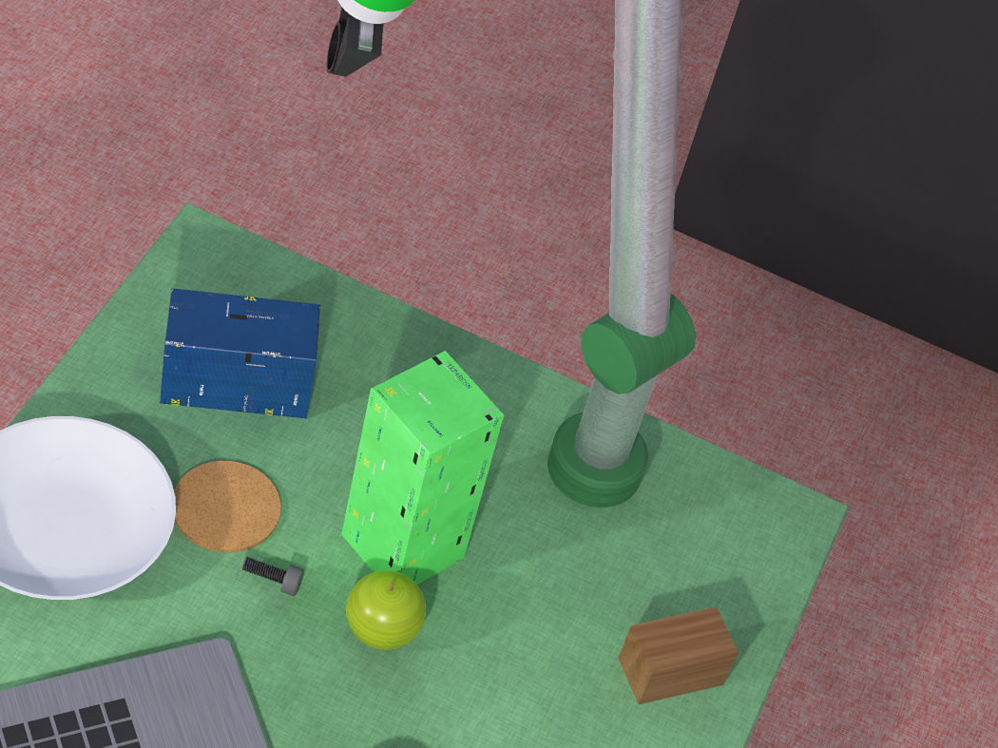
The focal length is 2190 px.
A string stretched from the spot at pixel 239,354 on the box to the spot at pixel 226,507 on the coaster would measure 0.12 metres.
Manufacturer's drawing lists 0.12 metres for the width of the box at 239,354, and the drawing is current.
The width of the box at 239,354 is 0.12 metres.
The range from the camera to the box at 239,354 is 1.74 metres.
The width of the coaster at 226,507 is 0.08 metres.
